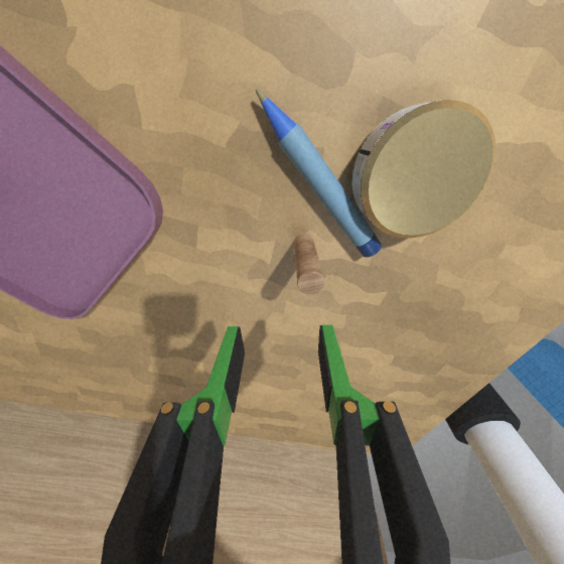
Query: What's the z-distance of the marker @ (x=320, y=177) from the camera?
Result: 6.8 in.
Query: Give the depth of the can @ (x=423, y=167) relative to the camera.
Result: 6 in.
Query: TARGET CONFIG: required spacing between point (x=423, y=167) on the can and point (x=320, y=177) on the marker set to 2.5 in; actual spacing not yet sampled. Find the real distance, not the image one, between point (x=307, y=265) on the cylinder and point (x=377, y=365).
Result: 8.5 in.
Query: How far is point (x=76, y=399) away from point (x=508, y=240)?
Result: 22.8 in.
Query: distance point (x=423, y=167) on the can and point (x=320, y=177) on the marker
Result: 2.6 in.
